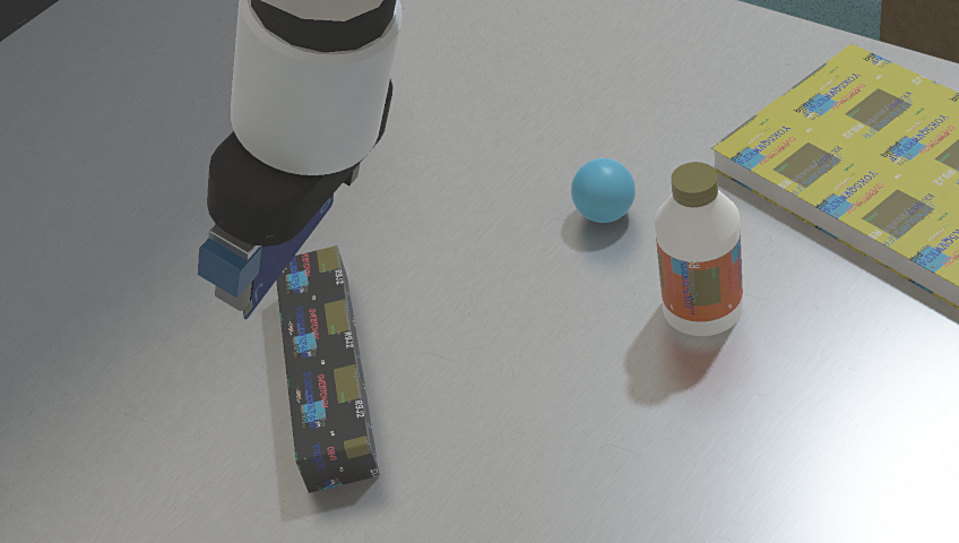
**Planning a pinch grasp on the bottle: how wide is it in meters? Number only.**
0.055

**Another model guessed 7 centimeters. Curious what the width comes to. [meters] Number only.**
0.055

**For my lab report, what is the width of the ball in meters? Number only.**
0.047

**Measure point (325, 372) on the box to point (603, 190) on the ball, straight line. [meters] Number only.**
0.249

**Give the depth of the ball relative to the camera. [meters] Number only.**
1.048

